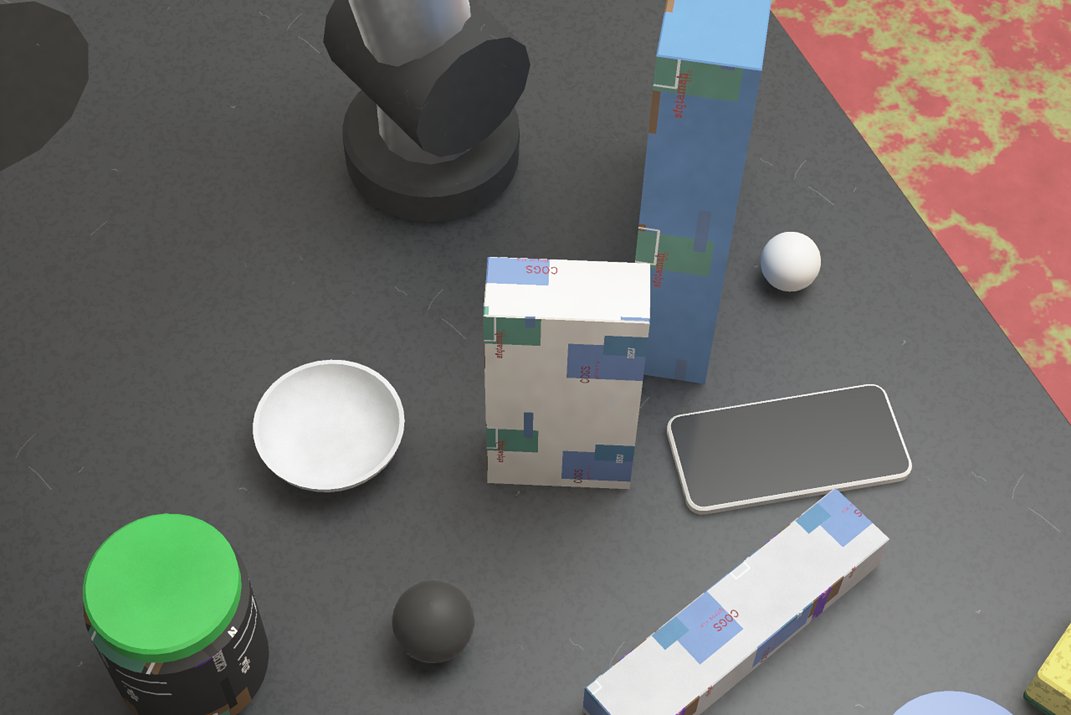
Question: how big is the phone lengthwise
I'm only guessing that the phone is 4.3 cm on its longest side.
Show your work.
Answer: Depth ~ 104.8 cm
Edge pixels: (676, 467), (898, 429)
Span in the image = sqrt((898 - 676)**2 + (467 - 429)**2) = 225 px
Focal length ~ 1670 px
Physical span = depth * span in the image / focal length = 104.8 * 225 / 1670 = 14.1 cm
